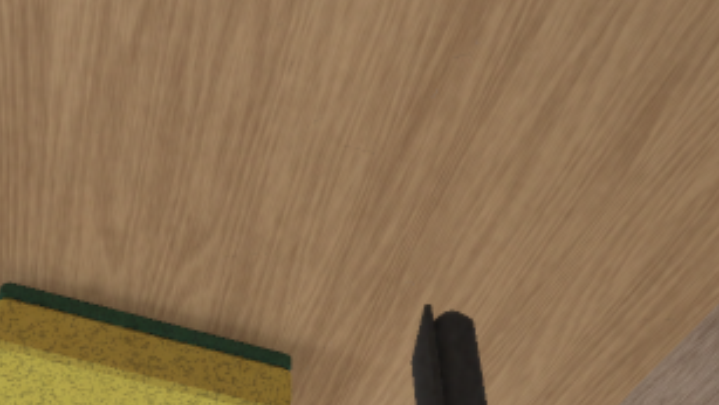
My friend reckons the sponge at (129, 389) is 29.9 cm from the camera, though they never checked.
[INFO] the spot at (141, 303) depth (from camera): 33.8 cm
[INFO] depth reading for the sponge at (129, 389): 33.3 cm
